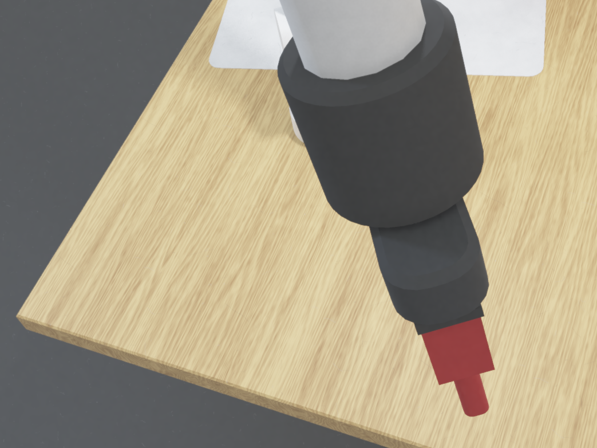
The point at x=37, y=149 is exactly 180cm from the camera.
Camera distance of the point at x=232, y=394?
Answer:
70.4cm
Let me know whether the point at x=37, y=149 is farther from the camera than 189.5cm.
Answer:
No
